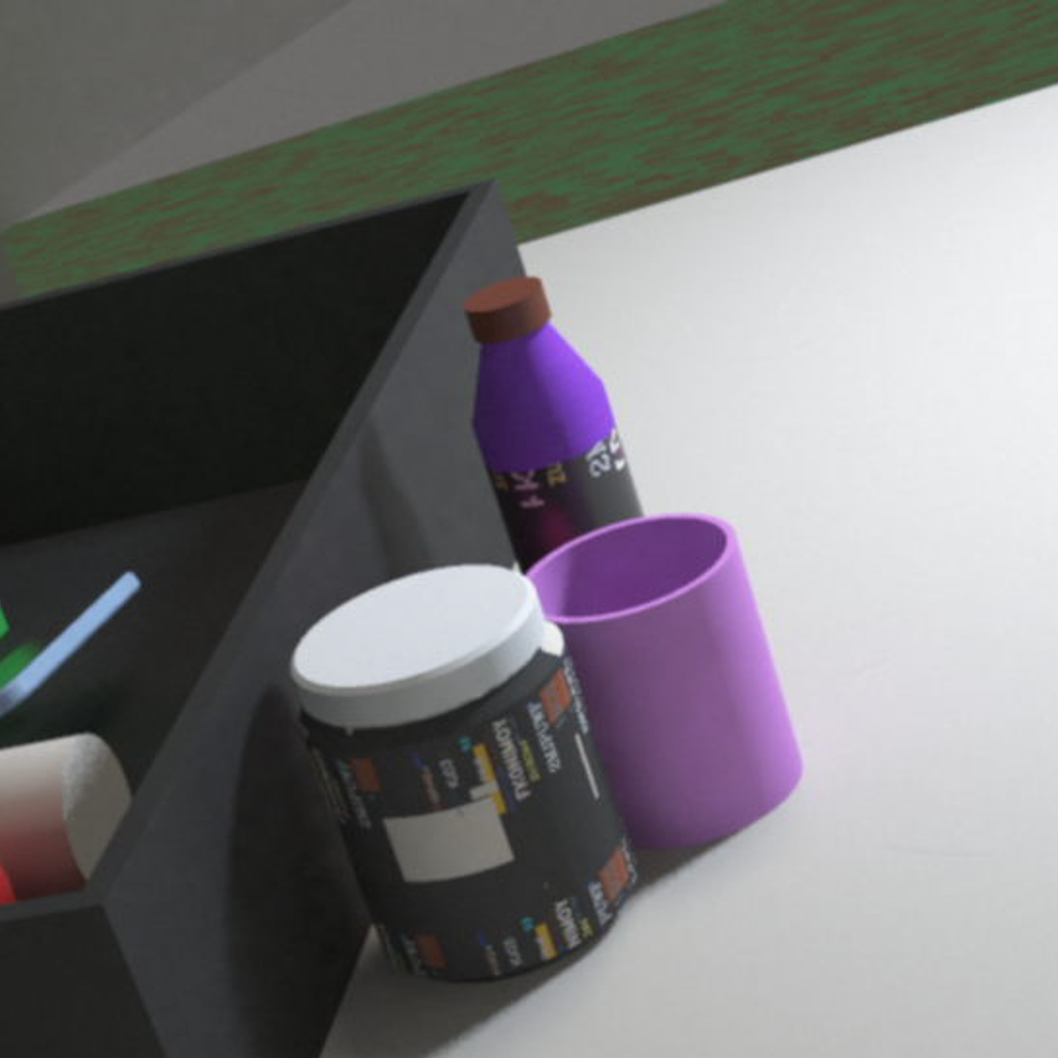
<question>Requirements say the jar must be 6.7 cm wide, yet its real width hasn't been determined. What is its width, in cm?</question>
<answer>8.5 cm</answer>
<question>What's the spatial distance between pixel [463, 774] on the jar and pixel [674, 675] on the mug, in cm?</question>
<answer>9.1 cm</answer>
